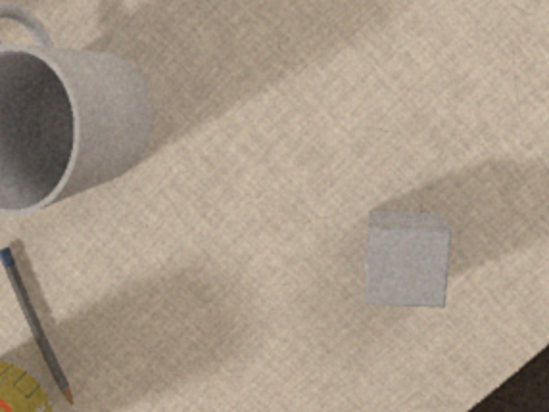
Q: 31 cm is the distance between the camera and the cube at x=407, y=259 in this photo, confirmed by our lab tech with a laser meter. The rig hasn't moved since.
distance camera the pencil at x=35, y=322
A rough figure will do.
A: roughly 40 cm
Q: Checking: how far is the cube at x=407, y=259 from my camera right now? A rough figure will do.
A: 31 cm
